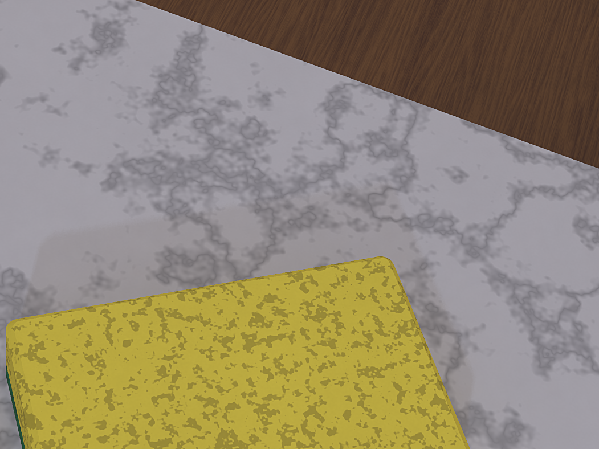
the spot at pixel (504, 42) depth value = 62.1 inches
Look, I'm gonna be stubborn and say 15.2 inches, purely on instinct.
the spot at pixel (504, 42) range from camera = 62.1 inches
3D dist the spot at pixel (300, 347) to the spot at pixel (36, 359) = 2.8 inches
